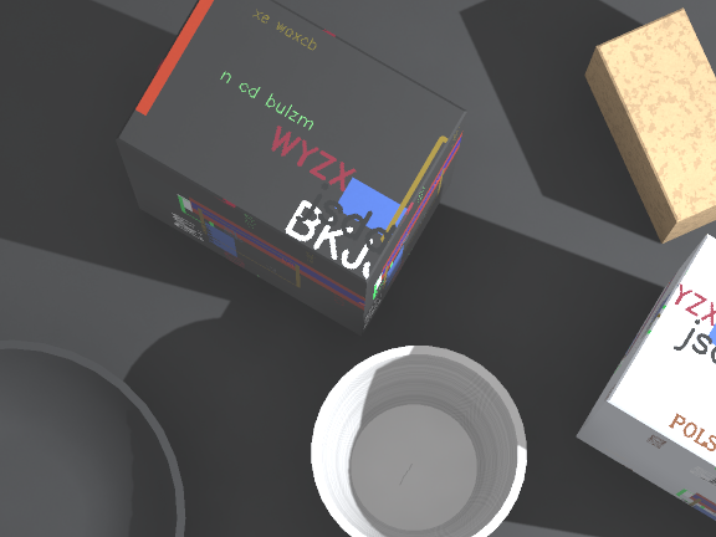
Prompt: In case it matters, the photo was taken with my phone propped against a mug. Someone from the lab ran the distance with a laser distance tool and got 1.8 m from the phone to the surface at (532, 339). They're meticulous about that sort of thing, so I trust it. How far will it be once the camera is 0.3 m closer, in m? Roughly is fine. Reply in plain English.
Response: Going by the figure you gave, it's 1.5 m.

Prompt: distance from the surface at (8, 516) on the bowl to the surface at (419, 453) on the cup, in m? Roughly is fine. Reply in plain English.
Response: Measured point to point, the surface at (8, 516) on the bowl and the surface at (419, 453) on the cup are 0.2 m apart.

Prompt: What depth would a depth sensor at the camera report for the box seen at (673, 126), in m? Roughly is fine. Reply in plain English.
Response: In camera coordinates, the box seen at (673, 126) has a depth of 1.7 m.

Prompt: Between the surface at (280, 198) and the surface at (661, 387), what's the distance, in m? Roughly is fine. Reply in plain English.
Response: The vector from the surface at (280, 198) to the surface at (661, 387) has a length of 0.2 m.

